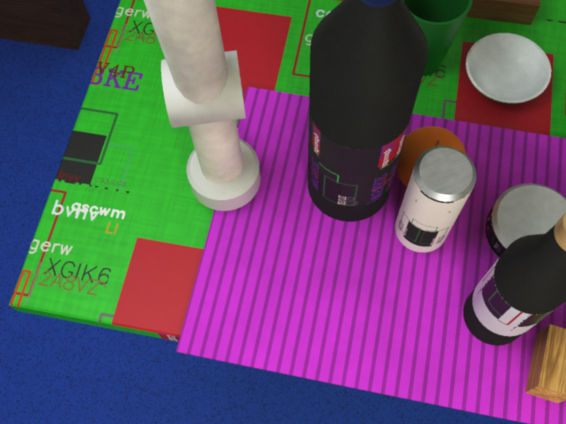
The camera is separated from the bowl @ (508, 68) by 76.8 centimeters.
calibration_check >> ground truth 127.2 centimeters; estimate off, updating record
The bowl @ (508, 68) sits 127.2 centimeters from the camera.
